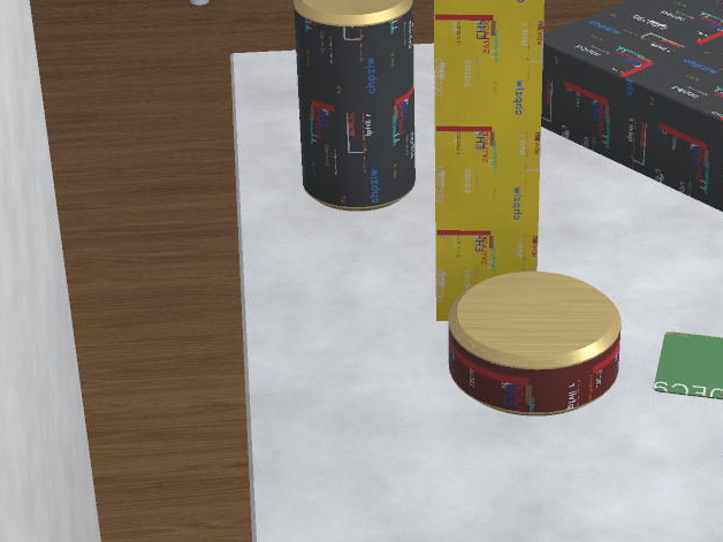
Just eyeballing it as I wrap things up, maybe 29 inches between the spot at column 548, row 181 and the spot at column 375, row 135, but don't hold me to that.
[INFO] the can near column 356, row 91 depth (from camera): 39.5 inches.
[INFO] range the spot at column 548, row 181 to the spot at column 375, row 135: 4.7 inches.
